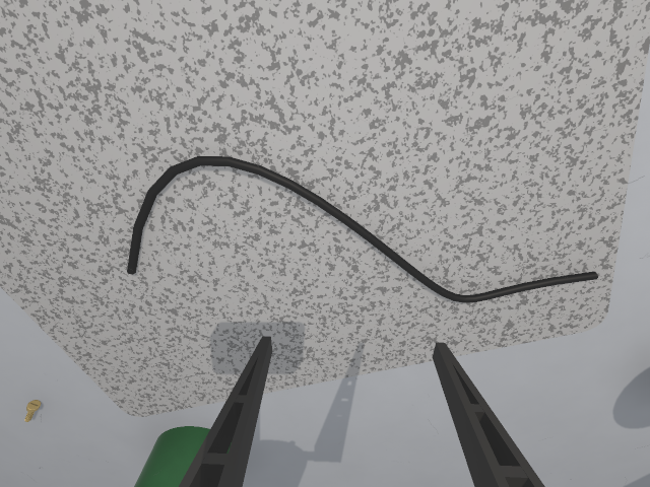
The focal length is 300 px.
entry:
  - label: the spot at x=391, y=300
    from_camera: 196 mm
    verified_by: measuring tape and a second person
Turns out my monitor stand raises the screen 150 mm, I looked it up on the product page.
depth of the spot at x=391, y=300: 196 mm
